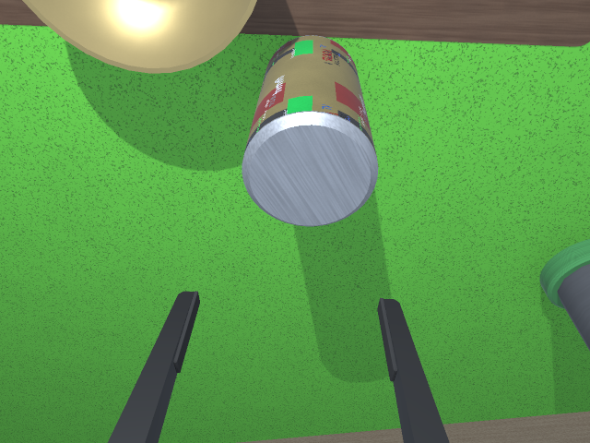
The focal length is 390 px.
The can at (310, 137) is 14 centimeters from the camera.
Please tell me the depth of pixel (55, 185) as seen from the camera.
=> ~28.4 centimeters
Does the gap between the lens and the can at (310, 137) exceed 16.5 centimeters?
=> no
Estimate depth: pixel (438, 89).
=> ~22.8 centimeters
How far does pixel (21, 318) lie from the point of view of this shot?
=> ~39.8 centimeters
